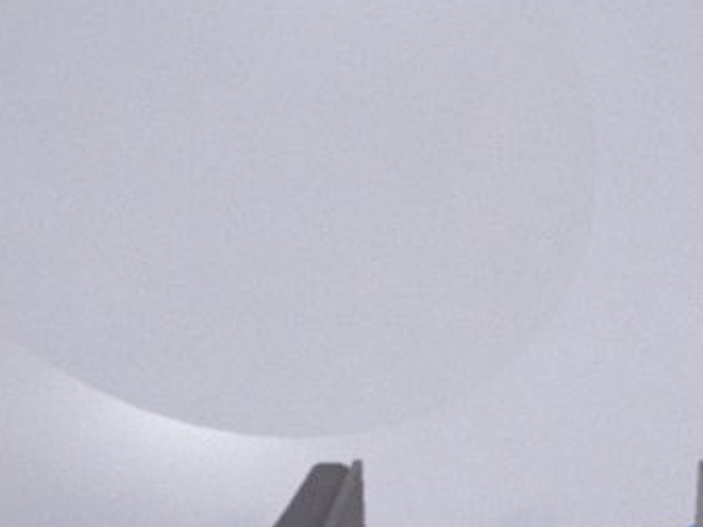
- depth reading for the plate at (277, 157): 6 in
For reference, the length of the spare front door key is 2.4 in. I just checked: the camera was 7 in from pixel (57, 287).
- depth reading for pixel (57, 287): 7 in
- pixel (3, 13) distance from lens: 6 in
